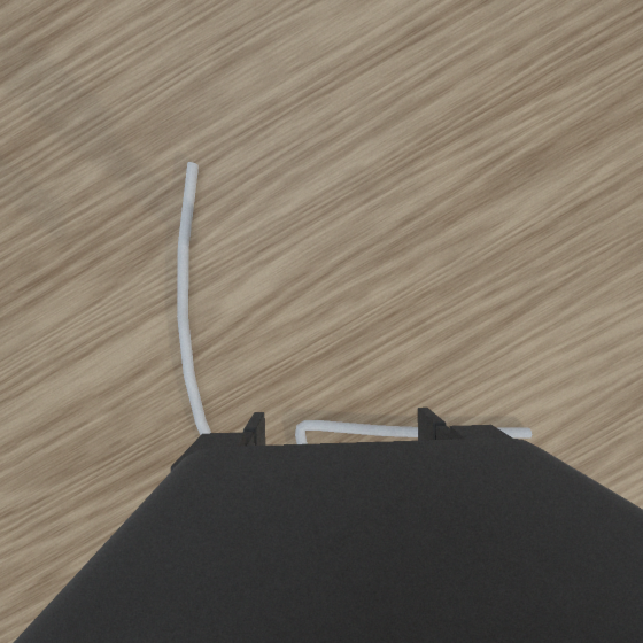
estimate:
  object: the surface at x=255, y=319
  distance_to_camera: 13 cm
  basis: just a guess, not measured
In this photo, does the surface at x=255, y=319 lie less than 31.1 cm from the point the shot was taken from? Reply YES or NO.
YES.
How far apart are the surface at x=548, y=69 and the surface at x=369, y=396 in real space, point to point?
I get 24.7 cm.
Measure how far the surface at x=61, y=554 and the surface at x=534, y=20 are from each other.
Roughly 48.2 cm in a straight line.
